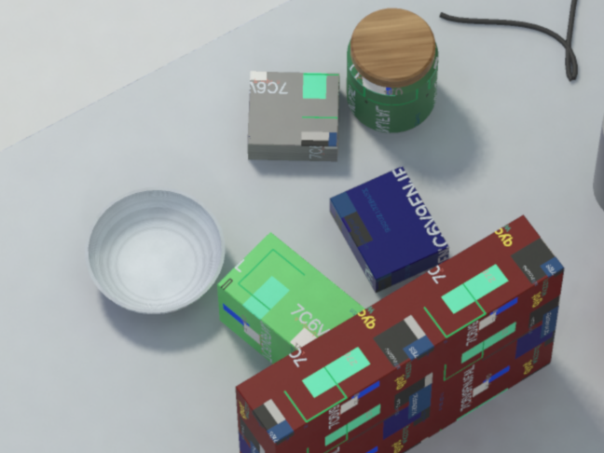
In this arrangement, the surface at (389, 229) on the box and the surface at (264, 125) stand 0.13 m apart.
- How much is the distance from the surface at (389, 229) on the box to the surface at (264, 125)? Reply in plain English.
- That's given as 0.13 m.
